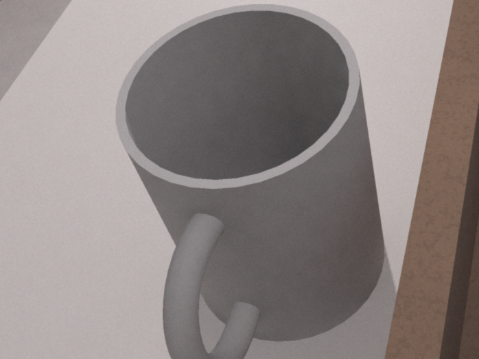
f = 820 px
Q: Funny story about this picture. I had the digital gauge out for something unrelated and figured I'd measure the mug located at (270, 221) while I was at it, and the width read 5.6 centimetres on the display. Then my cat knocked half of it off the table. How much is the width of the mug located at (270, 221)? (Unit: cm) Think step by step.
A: Real size ≈ 5.6 cm (from the question)
Answer: 5.6 cm
